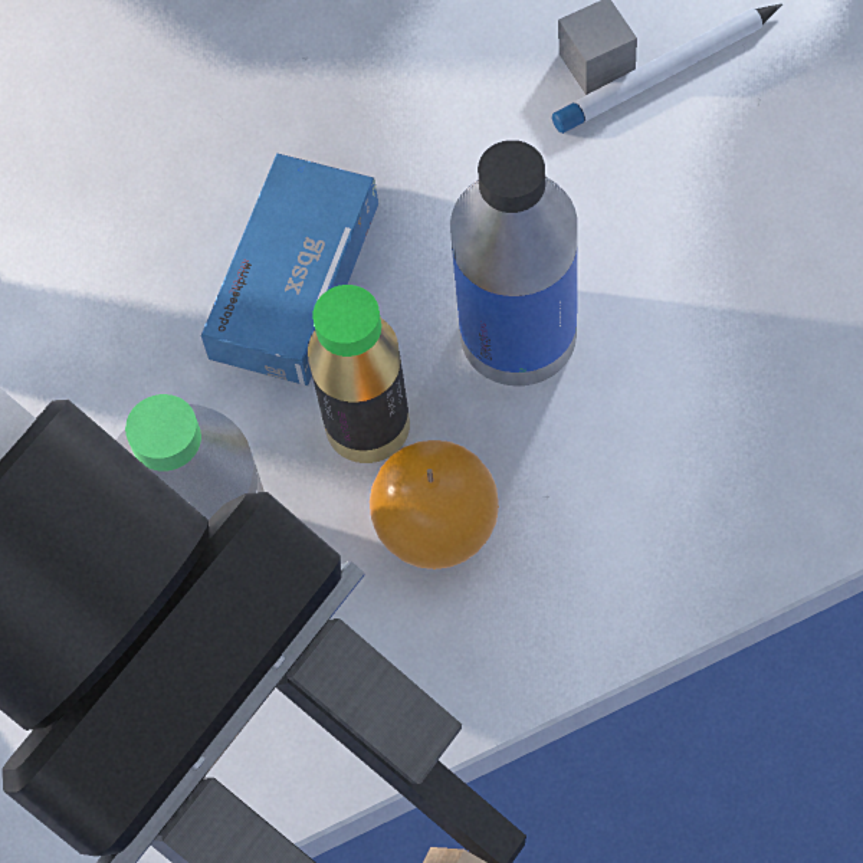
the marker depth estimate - 44.6 inches.
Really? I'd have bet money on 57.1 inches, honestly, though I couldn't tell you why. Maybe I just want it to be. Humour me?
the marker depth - 44.6 inches.
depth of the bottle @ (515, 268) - 38 inches.
